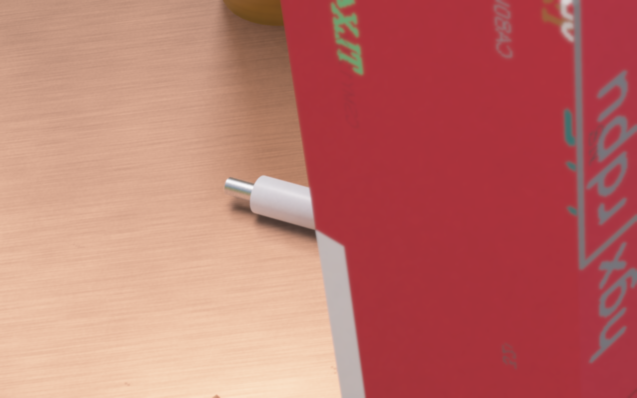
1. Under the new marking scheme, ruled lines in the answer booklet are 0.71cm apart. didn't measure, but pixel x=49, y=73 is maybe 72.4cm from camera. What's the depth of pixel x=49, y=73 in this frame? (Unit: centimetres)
It's about 61.2cm away.
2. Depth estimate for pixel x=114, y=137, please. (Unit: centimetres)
Maybe 58.5cm.
